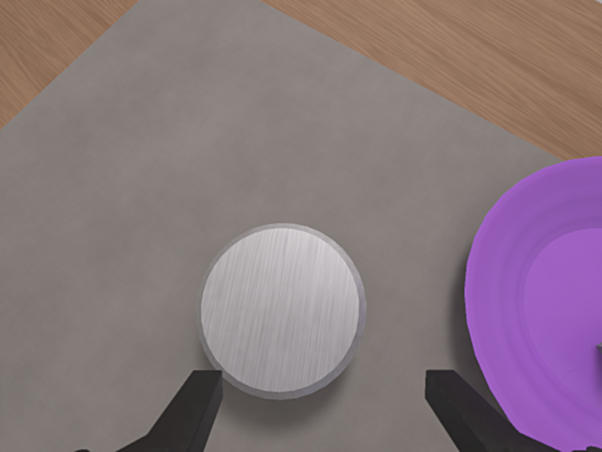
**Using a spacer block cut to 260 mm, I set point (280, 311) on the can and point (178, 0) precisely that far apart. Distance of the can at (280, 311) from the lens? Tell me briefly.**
Depth: 152 mm.

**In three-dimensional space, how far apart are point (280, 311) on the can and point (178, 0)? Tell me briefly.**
260 mm, as you mentioned.

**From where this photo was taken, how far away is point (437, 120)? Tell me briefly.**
It's 216 mm away.

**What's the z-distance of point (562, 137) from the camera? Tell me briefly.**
It's 208 mm away.

